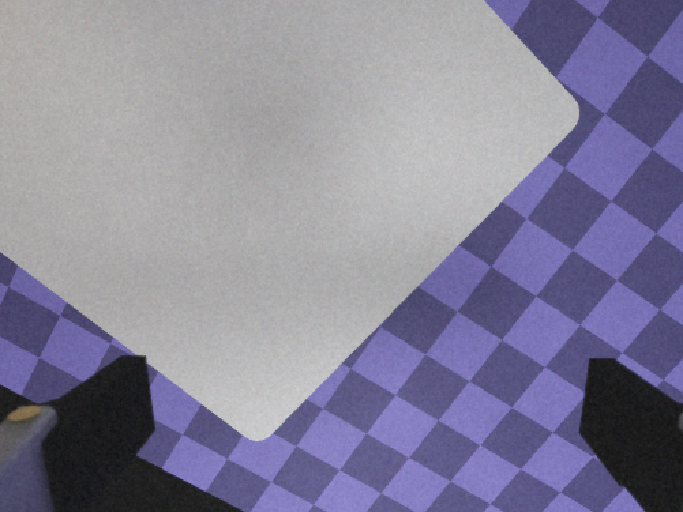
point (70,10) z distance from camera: 22.1 centimetres
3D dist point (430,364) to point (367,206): 9.4 centimetres
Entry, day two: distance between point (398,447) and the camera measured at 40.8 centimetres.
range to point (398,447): 40.8 centimetres
